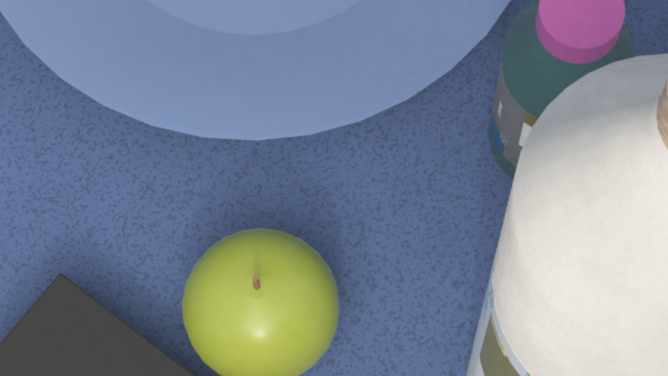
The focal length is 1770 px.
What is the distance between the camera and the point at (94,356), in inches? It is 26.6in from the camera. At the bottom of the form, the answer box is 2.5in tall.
26.6in

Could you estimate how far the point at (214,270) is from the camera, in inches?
26.1in

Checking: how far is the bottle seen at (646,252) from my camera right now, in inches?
17.3in

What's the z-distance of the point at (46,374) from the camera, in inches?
26.5in

